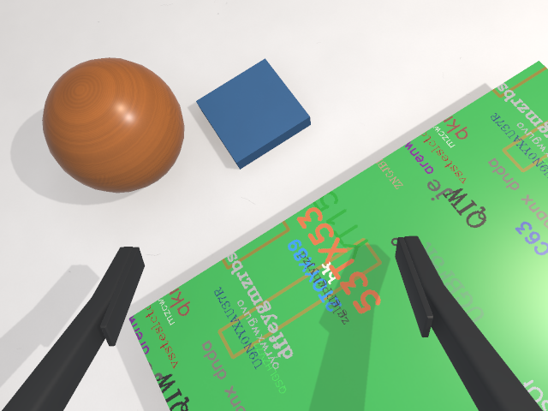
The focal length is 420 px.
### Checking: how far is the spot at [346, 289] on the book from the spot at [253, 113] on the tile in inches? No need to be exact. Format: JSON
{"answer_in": 4}

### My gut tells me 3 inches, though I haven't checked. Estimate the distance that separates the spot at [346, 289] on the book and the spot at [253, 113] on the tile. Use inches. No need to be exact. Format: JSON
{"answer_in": 4}

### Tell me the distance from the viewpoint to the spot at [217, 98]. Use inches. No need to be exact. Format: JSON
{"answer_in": 9}

